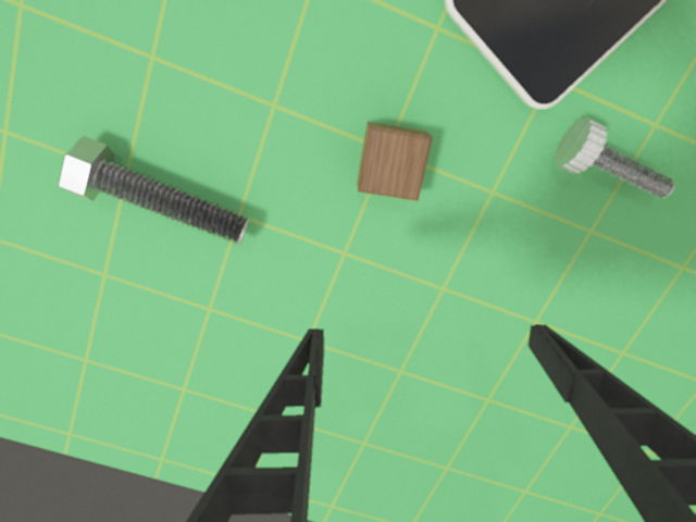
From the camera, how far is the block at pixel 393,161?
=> 21.5 centimeters
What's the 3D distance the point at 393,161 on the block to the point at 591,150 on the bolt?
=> 8.6 centimeters
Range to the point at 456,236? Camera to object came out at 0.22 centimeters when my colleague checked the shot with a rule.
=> About 25.2 centimeters, going by the photo. Is 0.22 centimeters a typo?
